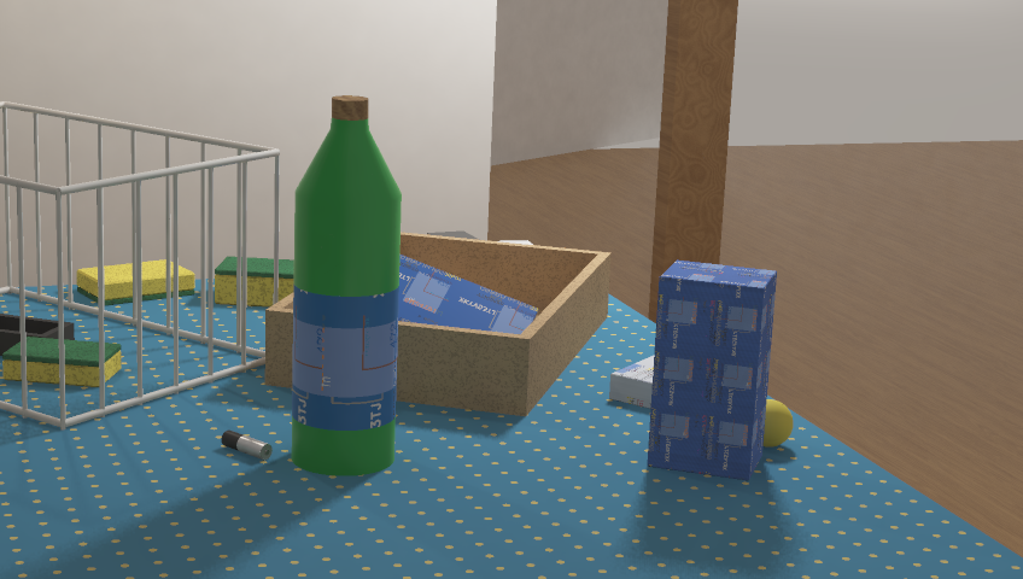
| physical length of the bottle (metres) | 0.32 |
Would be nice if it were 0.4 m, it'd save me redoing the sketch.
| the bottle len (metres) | 0.32 |
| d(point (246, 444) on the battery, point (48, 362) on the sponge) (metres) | 0.28 |
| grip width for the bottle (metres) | 0.09 |
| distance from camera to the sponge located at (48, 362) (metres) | 1.71 |
